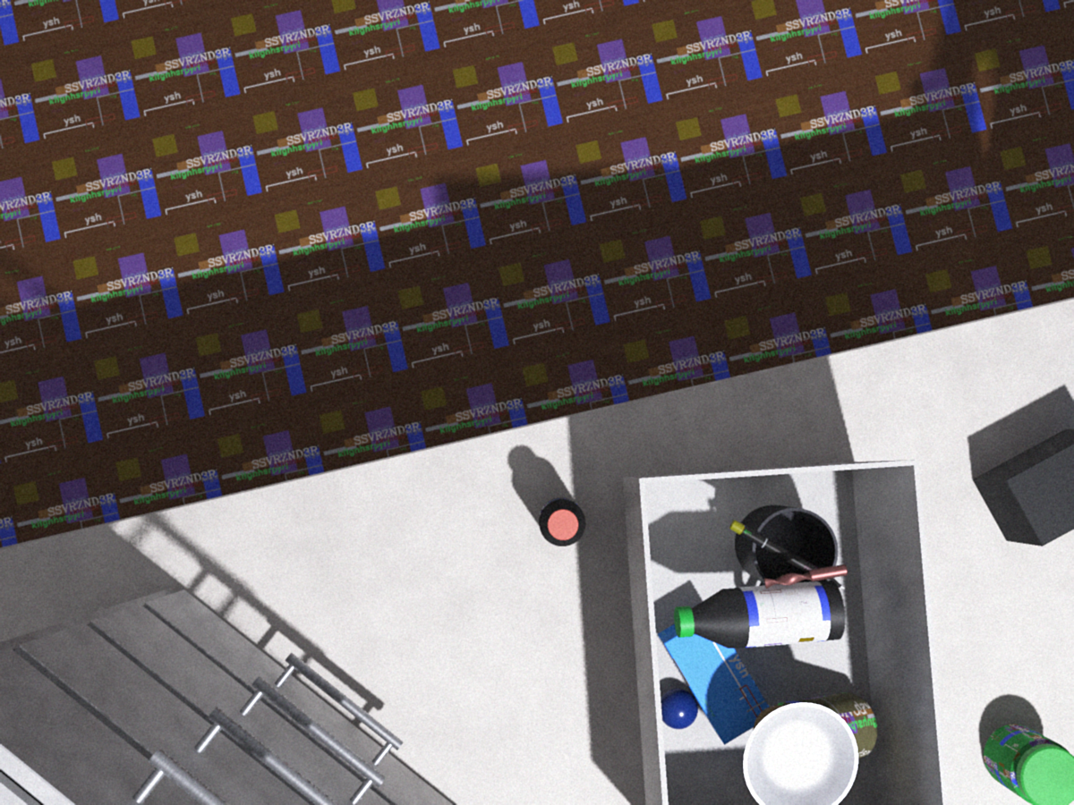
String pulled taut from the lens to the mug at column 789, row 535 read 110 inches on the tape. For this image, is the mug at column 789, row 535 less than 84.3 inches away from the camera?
No.
